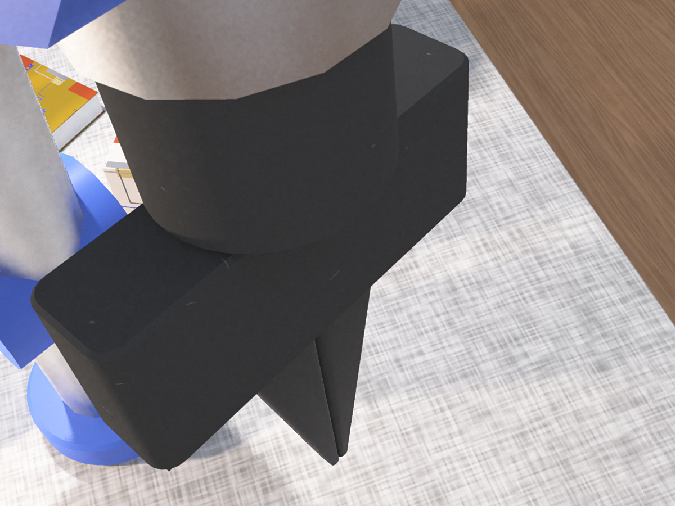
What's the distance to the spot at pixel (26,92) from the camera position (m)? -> I'd estimate 0.43 m.
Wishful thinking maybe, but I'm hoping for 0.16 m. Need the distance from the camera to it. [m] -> That's 0.43 m.
